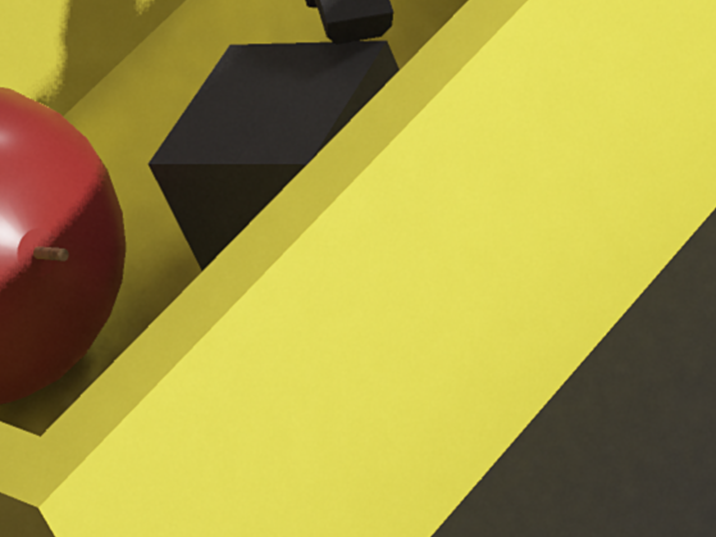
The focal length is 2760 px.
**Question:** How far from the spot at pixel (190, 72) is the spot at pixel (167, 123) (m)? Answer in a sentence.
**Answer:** A string stretched from the spot at pixel (167, 123) to the spot at pixel (190, 72) would measure 0.02 m.

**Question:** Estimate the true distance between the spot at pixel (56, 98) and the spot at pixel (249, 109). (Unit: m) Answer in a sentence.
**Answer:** In the real scene, the spot at pixel (56, 98) and the spot at pixel (249, 109) are separated by 0.115 m, point to point.

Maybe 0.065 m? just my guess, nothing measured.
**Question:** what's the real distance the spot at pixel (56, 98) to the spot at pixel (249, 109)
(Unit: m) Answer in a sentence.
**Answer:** In the real scene, the spot at pixel (56, 98) and the spot at pixel (249, 109) are separated by 0.115 m, point to point.

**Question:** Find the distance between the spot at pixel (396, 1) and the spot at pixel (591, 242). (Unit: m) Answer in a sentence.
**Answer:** The Euclidean distance from the spot at pixel (396, 1) to the spot at pixel (591, 242) measures 0.145 m.

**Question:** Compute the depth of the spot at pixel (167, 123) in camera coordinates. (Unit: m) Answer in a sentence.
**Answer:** The camera sees the spot at pixel (167, 123) at a depth of 0.671 m.

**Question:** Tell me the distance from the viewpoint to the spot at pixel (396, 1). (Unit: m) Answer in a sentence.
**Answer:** Relative to the camera, the spot at pixel (396, 1) sits at a depth of 0.676 m.

